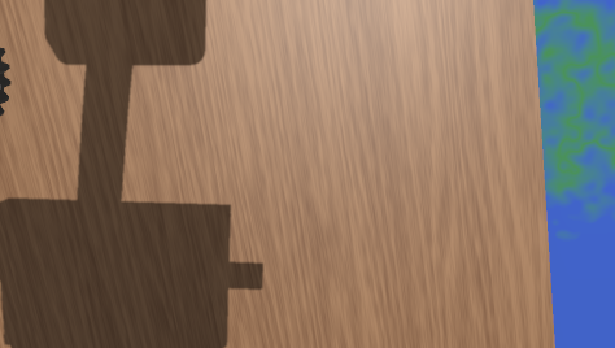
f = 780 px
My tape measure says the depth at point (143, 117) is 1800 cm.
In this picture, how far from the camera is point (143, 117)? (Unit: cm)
1800 cm can't be right. It looks like about 29.5 cm.
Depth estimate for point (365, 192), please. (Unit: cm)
about 30.6 cm
